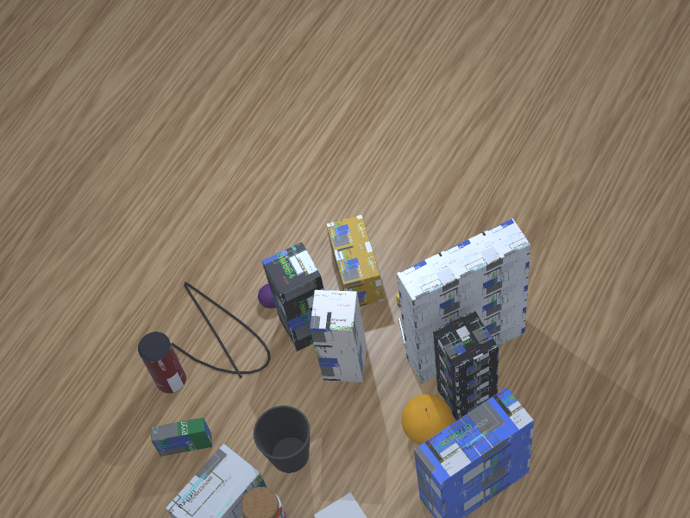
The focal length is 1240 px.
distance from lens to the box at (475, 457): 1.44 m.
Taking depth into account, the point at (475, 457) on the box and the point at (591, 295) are 0.39 m apart.
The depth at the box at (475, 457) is 1.44 m.
